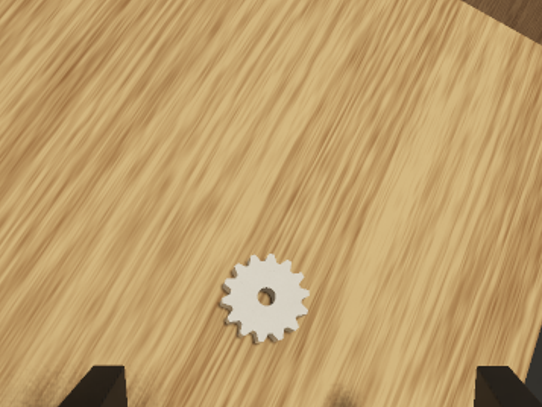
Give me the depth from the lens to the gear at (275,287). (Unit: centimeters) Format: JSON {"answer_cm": 25.9}
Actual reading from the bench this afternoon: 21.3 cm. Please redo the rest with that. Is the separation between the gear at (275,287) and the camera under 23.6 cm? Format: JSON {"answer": true}
